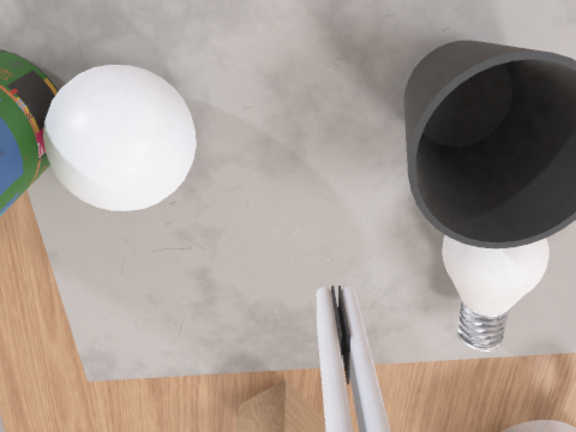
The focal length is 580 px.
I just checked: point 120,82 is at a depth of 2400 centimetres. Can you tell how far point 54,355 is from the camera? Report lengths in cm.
37.7 centimetres.

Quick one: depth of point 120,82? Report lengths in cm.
That 2400 centimetres doesn't fit this picture. I'd estimate 24.6 centimetres.

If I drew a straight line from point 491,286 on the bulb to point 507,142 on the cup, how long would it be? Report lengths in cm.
7.2 centimetres.

